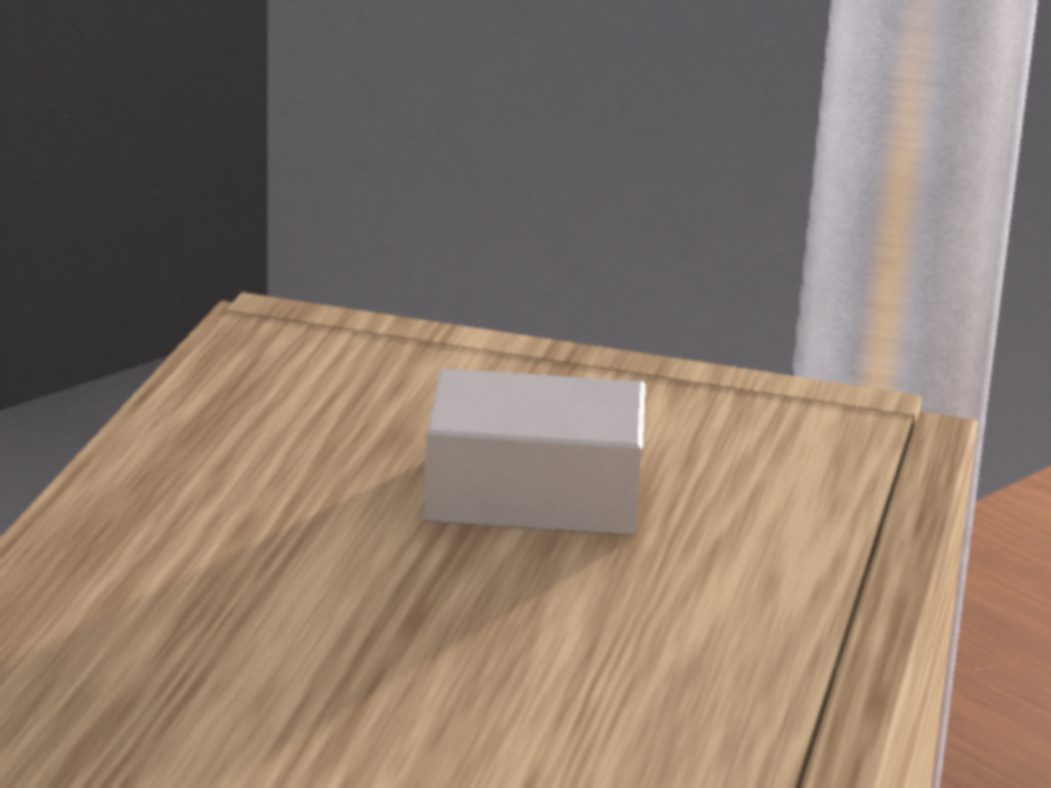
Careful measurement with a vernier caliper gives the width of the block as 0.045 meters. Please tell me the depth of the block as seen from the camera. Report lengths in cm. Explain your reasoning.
True span ~ 4.5 cm (given)
Opposite edges: (427, 444), (639, 458)
Span in pixels = sqrt((639 - 427)**2 + (458 - 444)**2) = 212 px
Focal length ~ 2720 px
Depth = focal length * true span / span in pixels = 2720 * 4.5 / 212 = 57.7 cm
